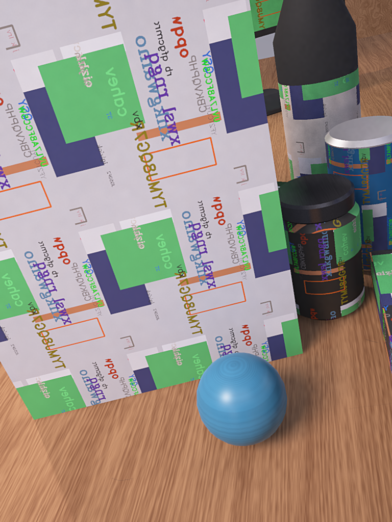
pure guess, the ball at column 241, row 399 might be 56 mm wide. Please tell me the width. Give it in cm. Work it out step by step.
Distance ≈ 29.5 cm
Endpoints: (208, 367), (274, 432)
Span in the image = √((274 − 208)² + (432 − 367)²) = 93 px
Focal length ≈ 490 px
Physical span = distance × span in the image ÷ focal length = 29.5 × 93 ÷ 490 = 5.6 cm
